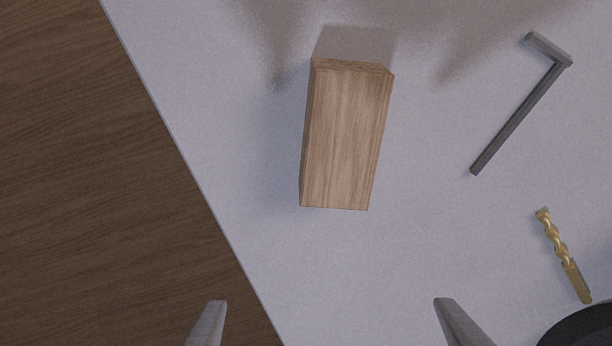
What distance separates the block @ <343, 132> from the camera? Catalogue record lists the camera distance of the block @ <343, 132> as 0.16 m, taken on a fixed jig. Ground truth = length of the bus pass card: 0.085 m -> 0.16 m.
